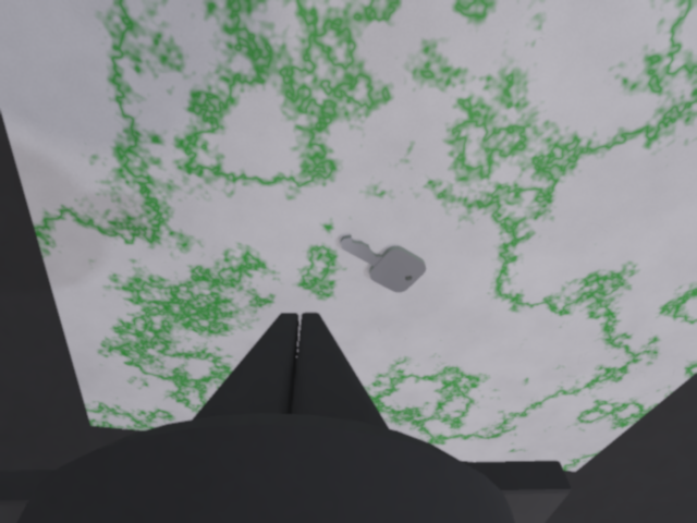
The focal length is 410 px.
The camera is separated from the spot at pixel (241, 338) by 0.27 m.
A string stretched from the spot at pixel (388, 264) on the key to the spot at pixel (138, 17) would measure 0.15 m.
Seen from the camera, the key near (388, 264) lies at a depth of 0.23 m.
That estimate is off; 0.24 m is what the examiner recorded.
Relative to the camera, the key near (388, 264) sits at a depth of 0.24 m.
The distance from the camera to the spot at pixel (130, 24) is 0.17 m.
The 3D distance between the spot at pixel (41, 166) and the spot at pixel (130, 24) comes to 0.09 m.
